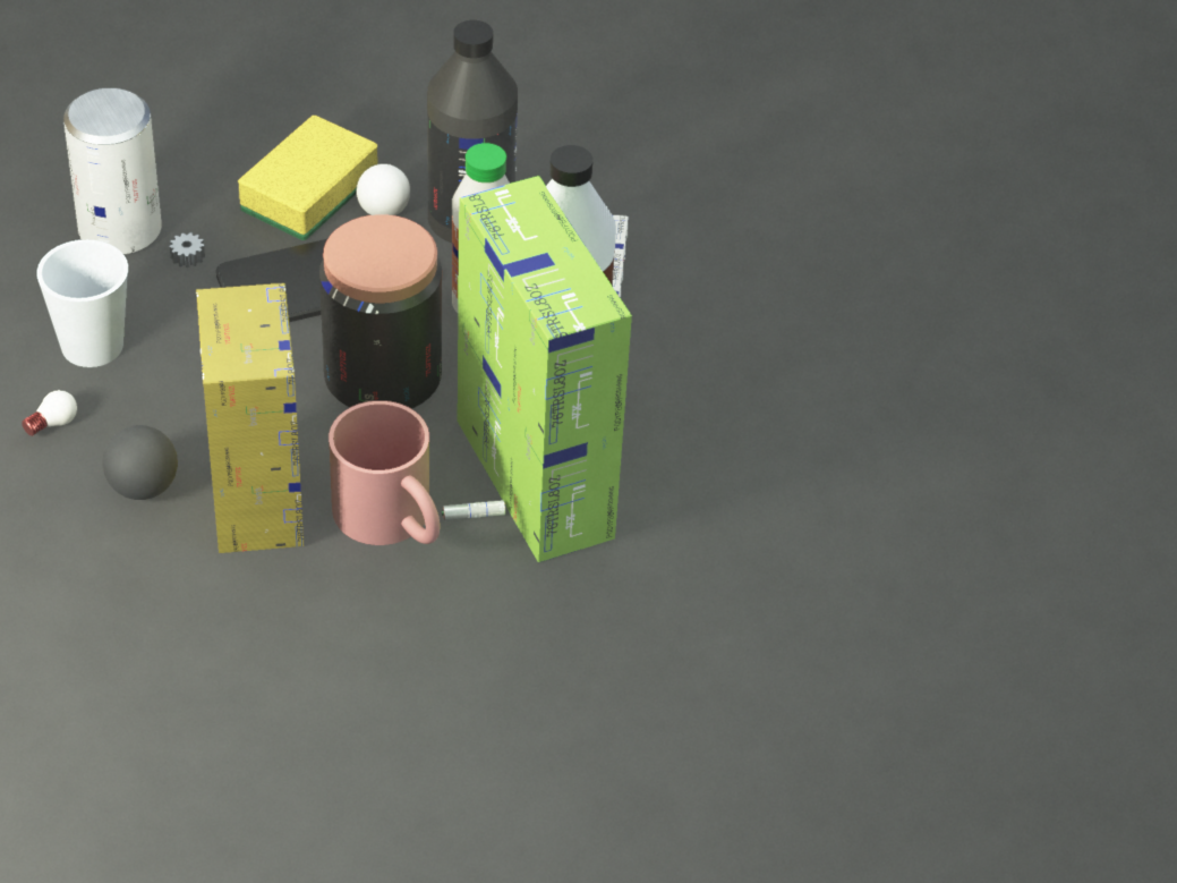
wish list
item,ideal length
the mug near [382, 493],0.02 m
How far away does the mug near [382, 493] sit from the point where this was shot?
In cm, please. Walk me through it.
Real span ≈ 10.2 cm
Edge pixels: (380, 401), (386, 544)
Span in the image = √((386 − 380)² + (544 − 401)²) = 143 px
Focal length ≈ 2640 px
Depth = focal length × real span / span in the image = 2640 × 10.2 / 143 = 188.3 cm
